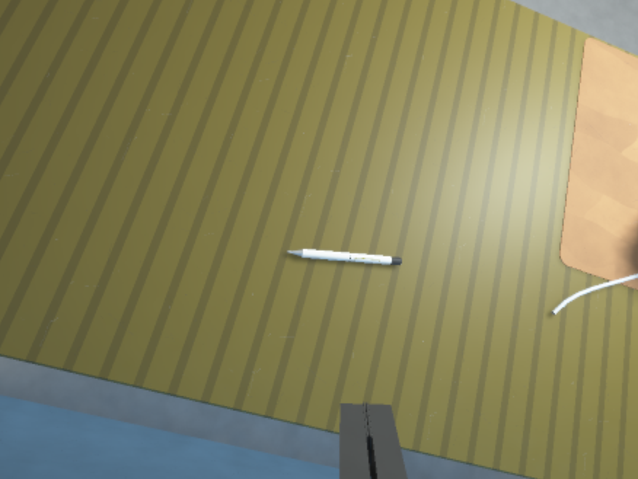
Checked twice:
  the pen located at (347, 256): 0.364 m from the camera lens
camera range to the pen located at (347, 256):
0.364 m
